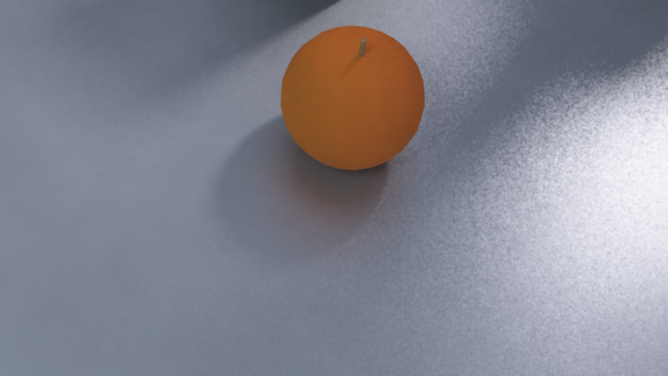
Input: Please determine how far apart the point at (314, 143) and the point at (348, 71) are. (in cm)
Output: 3.8
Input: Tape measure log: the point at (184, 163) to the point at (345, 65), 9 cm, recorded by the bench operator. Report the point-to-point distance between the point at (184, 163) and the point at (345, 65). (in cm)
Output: 9
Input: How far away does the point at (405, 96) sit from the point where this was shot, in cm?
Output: 43
